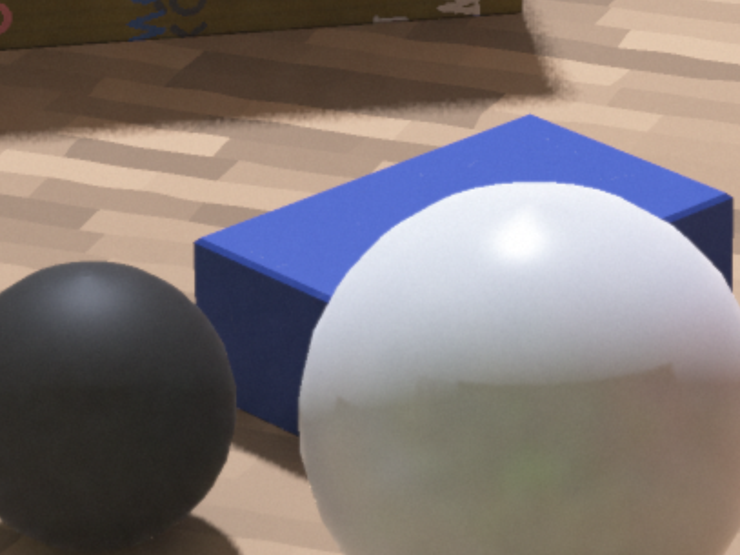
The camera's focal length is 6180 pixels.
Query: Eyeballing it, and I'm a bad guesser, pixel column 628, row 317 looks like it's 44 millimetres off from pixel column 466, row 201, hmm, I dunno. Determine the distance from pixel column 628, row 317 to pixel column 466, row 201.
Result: 33 millimetres
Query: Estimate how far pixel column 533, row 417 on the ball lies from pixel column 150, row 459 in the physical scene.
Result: 74 millimetres
